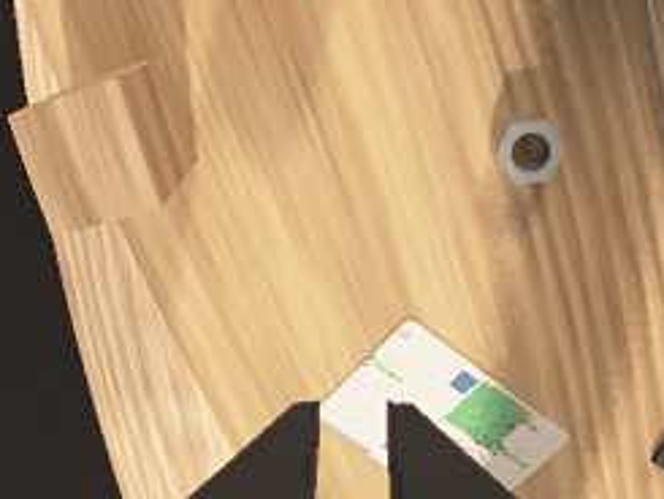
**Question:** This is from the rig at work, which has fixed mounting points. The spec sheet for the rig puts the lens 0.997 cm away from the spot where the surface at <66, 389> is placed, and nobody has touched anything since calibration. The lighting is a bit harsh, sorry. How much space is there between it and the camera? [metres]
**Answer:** It looks closer to 0.997 m, so I'd double-check that 0.997 cm.

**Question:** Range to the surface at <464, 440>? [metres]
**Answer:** 0.258 m

